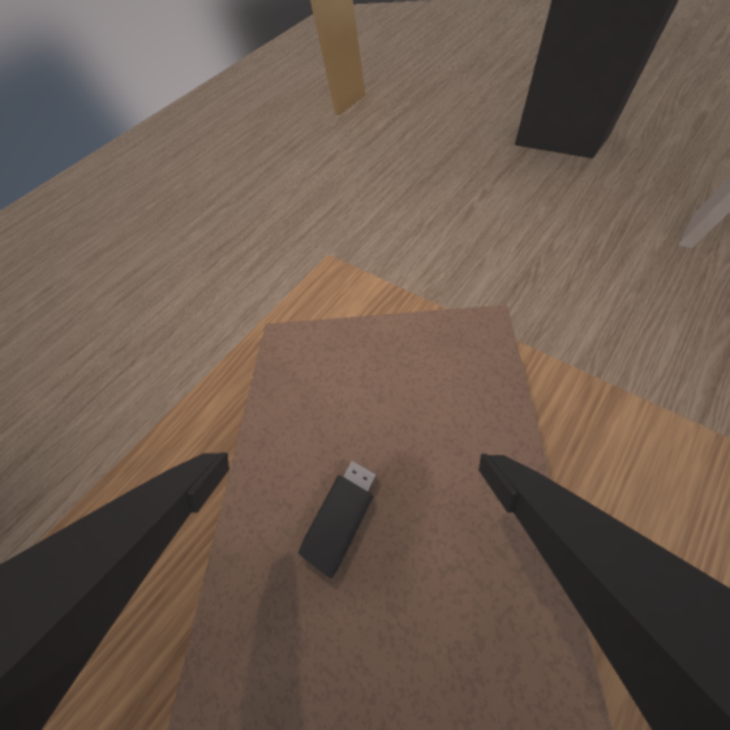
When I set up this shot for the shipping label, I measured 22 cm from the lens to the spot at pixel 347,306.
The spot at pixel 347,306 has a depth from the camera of 22 cm.
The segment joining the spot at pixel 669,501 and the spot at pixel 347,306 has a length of 21.2 cm.
